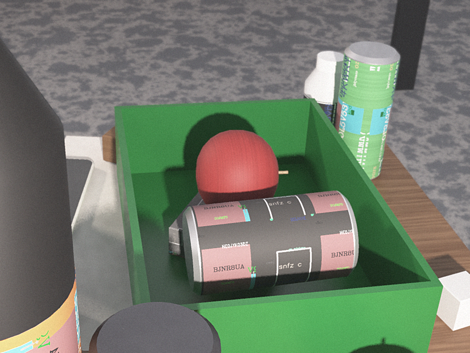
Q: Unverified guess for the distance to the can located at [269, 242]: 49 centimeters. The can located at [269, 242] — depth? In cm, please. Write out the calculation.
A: True span ≈ 12.7 cm
Edge pixels: (184, 252), (357, 231)
Span in the image = √((357 − 184)² + (252 − 231)²) = 174 px
Focal length ≈ 740 px
Distance = focal length × true span ÷ span in the image = 740 × 12.7 ÷ 174 = 54.0 cm
